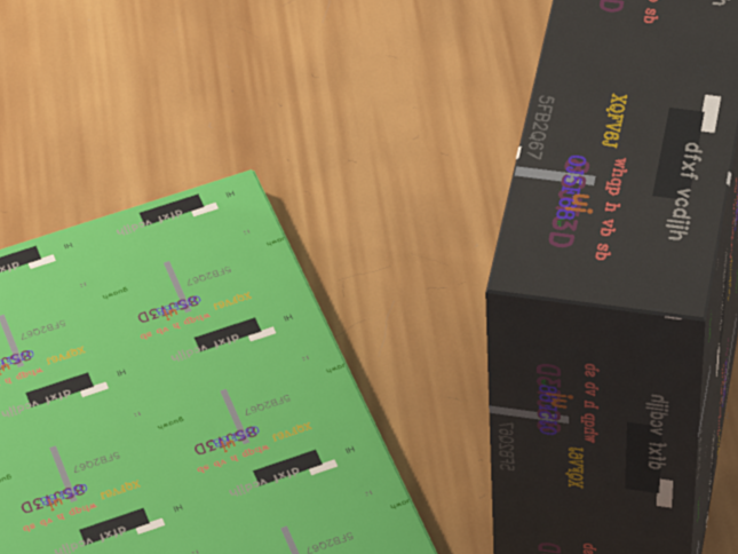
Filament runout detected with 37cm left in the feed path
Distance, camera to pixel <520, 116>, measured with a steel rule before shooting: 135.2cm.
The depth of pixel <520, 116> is 135.2cm.
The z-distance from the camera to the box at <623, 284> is 102cm.
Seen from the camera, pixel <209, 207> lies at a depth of 131cm.
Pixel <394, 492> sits 121.3cm from the camera.
